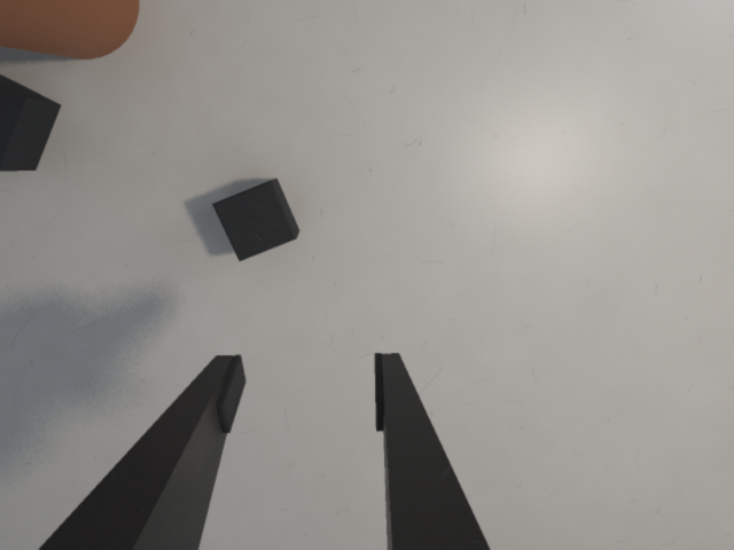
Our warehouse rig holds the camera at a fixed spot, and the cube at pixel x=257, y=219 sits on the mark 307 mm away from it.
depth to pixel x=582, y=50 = 339 mm.
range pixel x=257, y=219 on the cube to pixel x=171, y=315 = 113 mm.
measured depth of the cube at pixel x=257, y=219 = 307 mm.
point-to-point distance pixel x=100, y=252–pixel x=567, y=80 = 358 mm.
